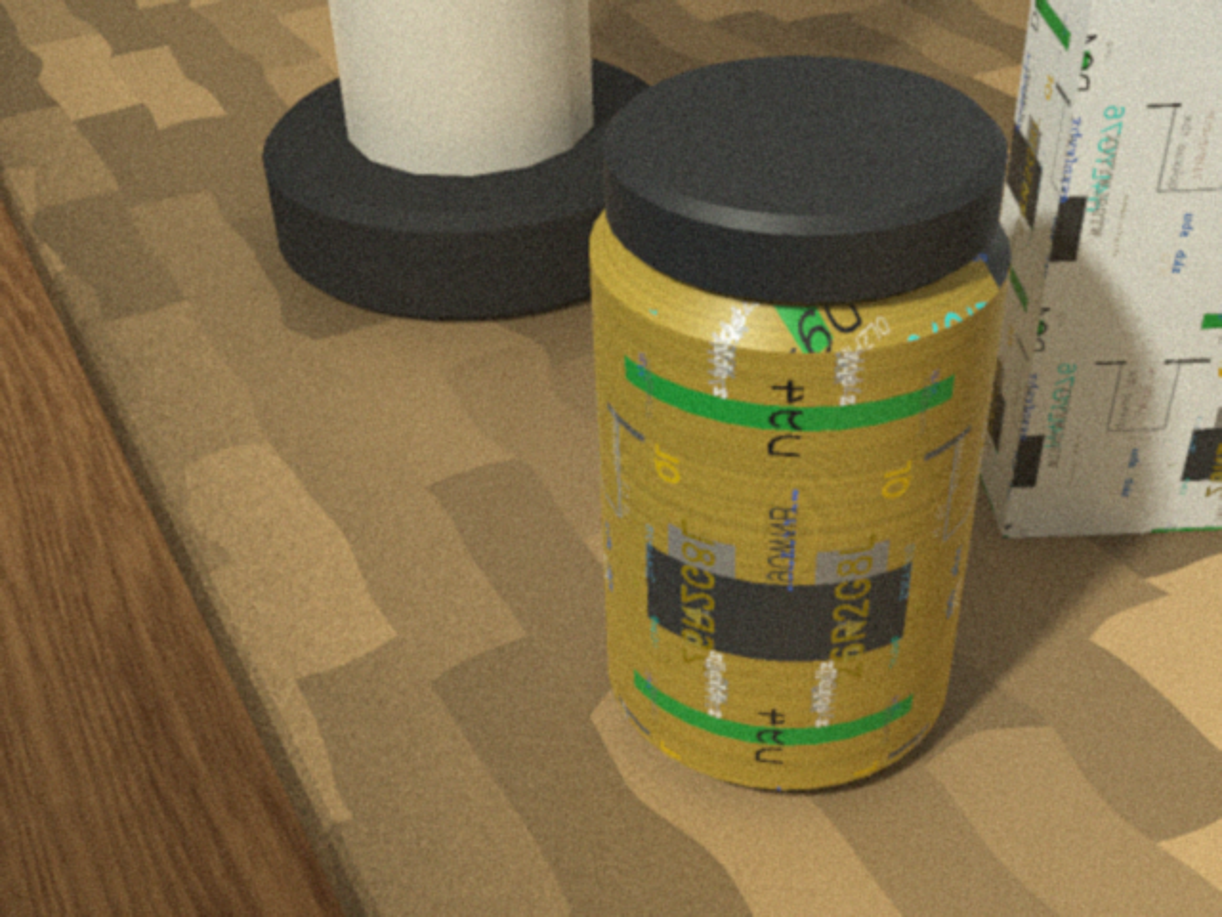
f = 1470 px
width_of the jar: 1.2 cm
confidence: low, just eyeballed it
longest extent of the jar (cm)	13.2
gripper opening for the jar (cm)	6.5
